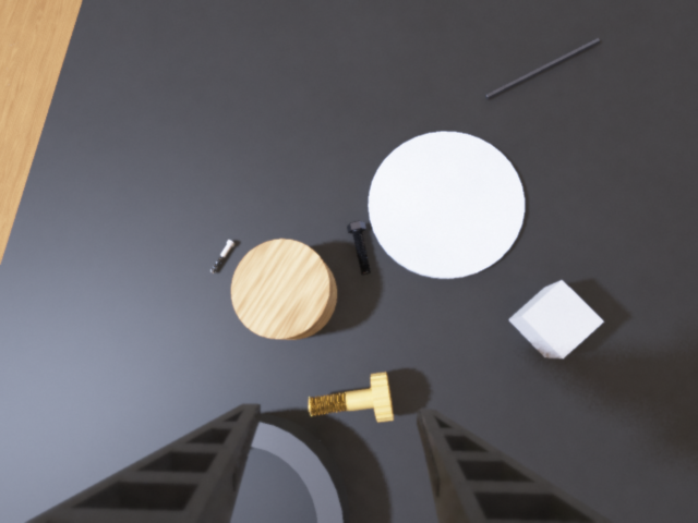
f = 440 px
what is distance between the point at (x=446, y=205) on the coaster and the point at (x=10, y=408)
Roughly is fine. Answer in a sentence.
The segment joining the point at (x=446, y=205) on the coaster and the point at (x=10, y=408) has a length of 28 centimetres.
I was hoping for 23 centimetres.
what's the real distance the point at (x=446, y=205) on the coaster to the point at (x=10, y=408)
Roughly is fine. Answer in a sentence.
Measured point to point, the point at (x=446, y=205) on the coaster and the point at (x=10, y=408) are 28 centimetres apart.
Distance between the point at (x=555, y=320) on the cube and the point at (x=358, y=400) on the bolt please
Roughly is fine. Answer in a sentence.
The segment joining the point at (x=555, y=320) on the cube and the point at (x=358, y=400) on the bolt has a length of 10 centimetres.
